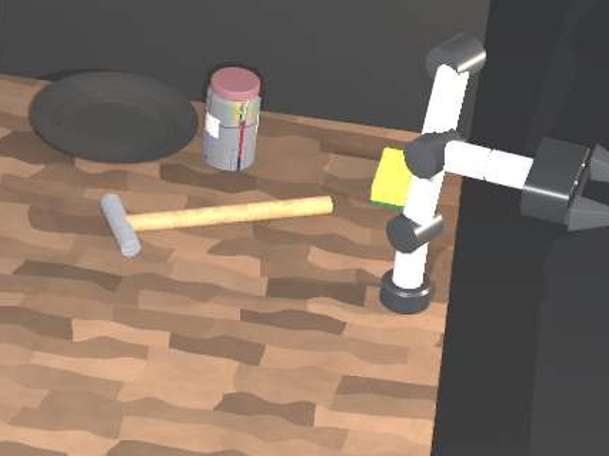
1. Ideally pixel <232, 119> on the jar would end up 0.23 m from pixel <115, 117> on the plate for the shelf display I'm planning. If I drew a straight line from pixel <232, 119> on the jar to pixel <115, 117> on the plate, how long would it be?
Around 0.21 m.
